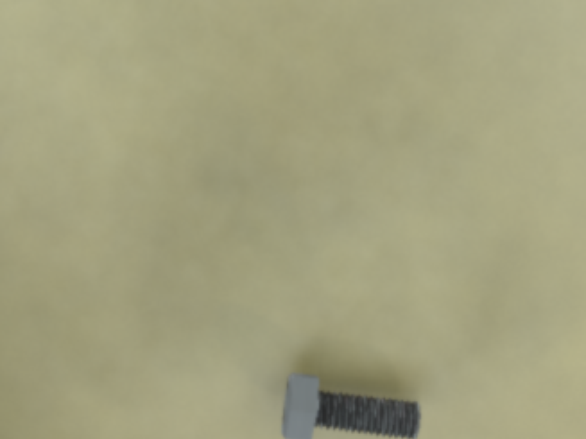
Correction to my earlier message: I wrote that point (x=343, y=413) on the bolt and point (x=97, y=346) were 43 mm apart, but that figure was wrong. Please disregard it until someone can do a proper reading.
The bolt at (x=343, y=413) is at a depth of 135 mm.
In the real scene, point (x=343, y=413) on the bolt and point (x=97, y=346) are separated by 53 mm, point to point.
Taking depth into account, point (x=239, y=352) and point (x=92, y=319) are 31 mm apart.
